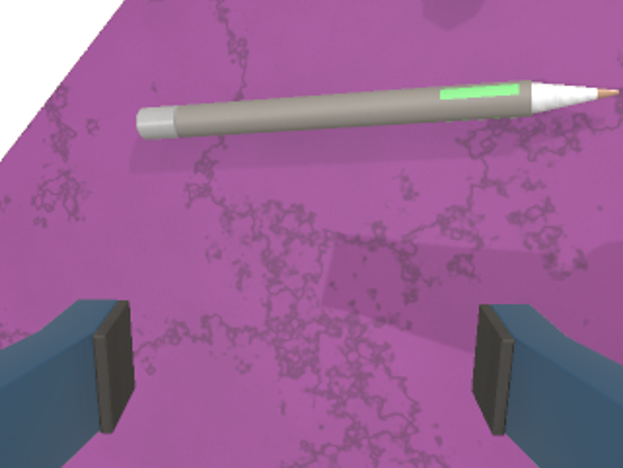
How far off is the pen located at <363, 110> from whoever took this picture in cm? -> 20.3 cm.
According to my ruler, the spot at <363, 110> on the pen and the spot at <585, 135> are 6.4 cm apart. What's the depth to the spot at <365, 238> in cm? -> 21.3 cm.
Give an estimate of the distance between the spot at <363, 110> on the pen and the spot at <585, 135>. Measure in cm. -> 6.4 cm.
